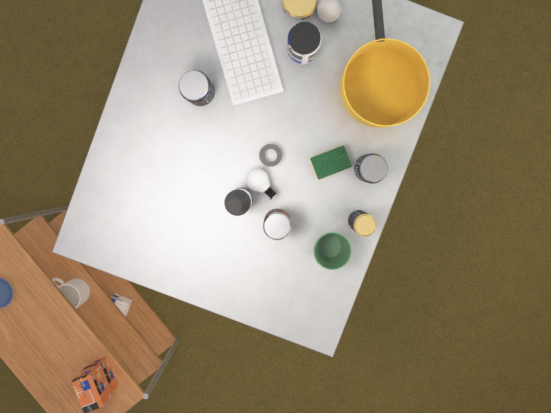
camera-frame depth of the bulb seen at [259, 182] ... 5.3 feet
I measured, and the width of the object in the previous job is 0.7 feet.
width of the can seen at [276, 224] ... 0.2 feet
